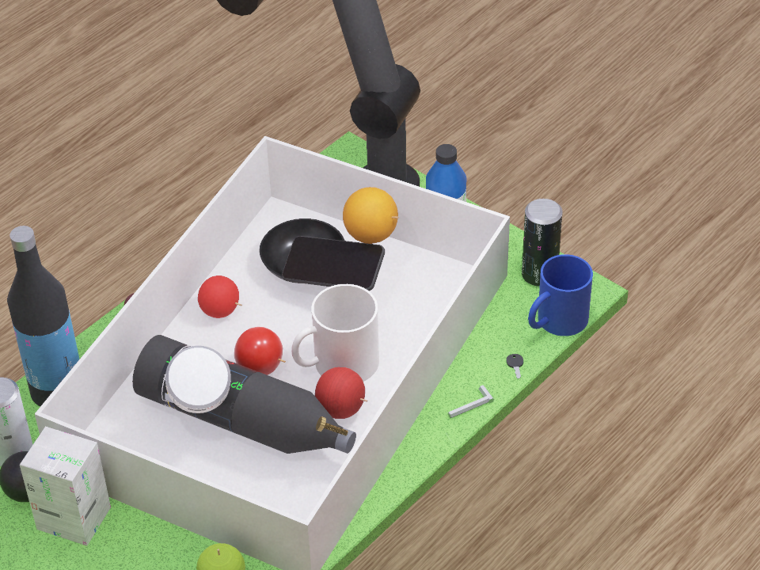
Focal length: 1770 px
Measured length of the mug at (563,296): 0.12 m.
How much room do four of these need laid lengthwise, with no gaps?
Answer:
0.48 m
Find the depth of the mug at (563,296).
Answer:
roughly 2.55 m
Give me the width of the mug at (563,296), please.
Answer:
roughly 0.08 m
